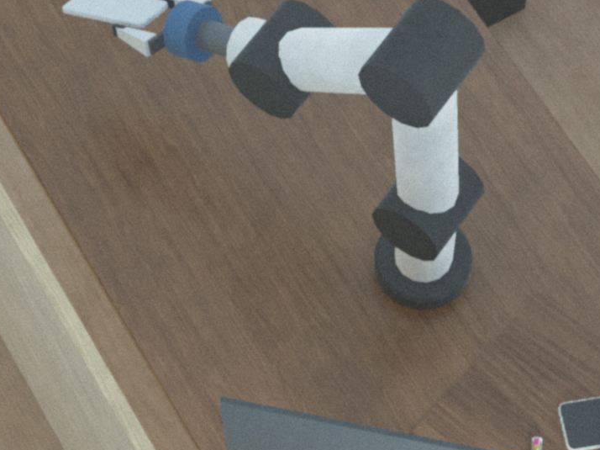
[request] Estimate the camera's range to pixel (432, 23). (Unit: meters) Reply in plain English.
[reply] The distance between the lens and pixel (432, 23) is 2.3 metres.
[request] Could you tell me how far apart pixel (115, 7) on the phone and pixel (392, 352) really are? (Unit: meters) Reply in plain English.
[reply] The 3D distance between pixel (115, 7) on the phone and pixel (392, 352) comes to 0.62 metres.
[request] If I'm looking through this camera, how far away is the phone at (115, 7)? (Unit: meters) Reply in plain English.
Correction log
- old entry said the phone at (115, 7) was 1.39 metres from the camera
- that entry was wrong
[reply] The depth of the phone at (115, 7) is 2.74 metres.
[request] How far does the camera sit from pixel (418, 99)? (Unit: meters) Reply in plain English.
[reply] The depth of pixel (418, 99) is 2.28 metres.
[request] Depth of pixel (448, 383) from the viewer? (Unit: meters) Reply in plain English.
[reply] The scene depth at pixel (448, 383) is 2.73 metres.
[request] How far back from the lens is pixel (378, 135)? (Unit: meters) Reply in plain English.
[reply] The z-distance from the camera to pixel (378, 135) is 2.91 metres.
